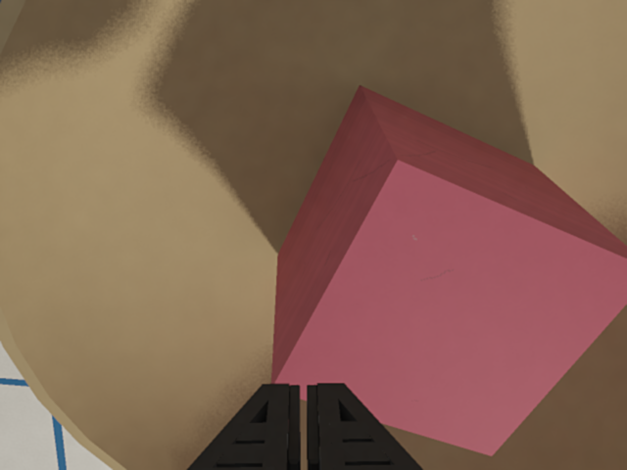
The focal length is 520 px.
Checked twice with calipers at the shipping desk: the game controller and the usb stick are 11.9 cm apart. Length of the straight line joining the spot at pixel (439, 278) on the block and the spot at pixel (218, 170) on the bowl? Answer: around 7.3 cm
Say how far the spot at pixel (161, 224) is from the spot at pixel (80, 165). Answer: around 2.9 cm
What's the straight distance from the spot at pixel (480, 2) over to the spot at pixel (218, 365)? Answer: around 12.4 cm
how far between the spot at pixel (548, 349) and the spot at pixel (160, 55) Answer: around 10.4 cm
